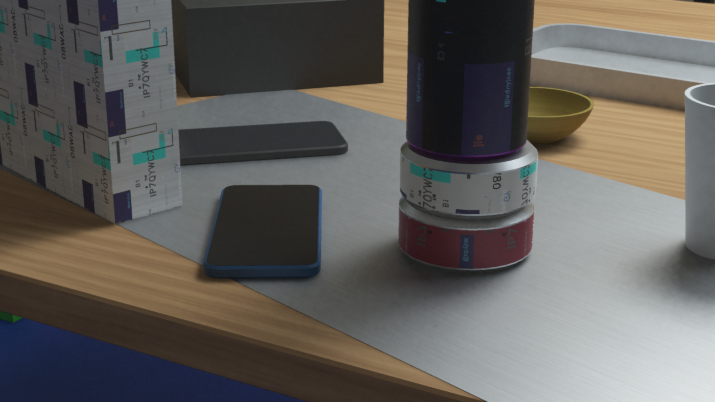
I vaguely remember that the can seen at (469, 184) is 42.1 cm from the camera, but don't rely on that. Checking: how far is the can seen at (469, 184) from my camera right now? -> ~66.8 cm.
